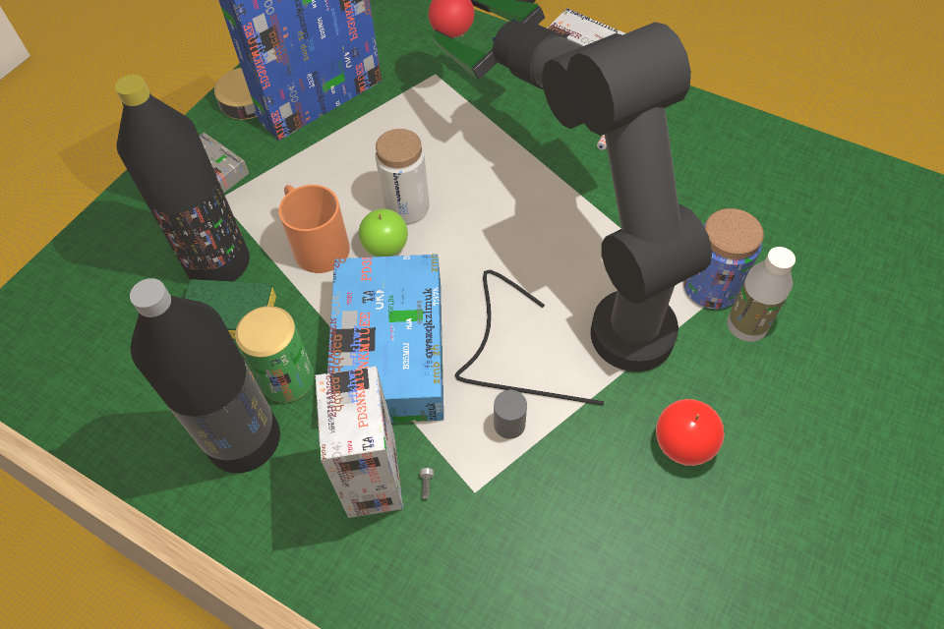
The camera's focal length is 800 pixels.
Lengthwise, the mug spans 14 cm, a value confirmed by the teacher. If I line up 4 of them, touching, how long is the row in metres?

It works out to 0.56 meters.

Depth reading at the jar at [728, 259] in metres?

The depth is 1.143 meters.

